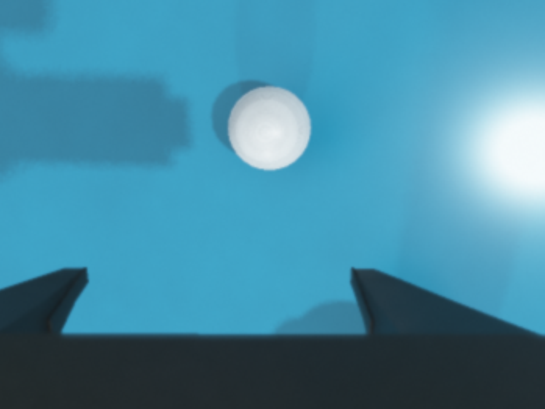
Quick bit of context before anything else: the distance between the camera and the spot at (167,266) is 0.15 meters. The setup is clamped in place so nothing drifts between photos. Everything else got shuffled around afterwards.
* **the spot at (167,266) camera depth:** 0.15 meters.
